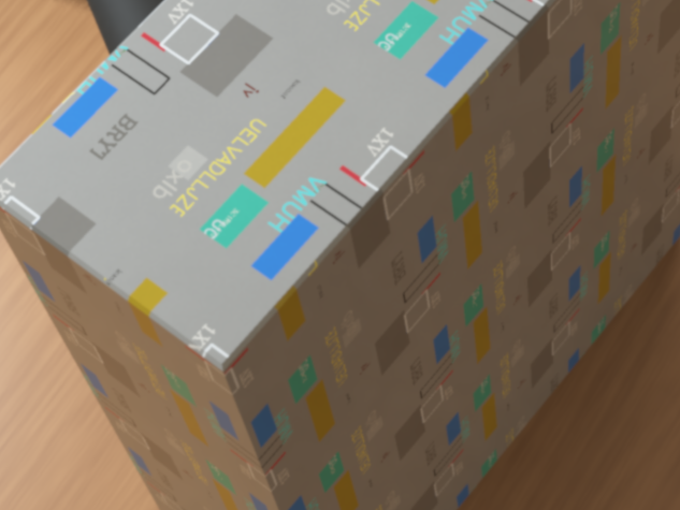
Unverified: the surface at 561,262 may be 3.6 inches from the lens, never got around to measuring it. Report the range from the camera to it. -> Maybe 18 inches.
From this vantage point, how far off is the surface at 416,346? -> The surface at 416,346 sits about 15.9 inches away.
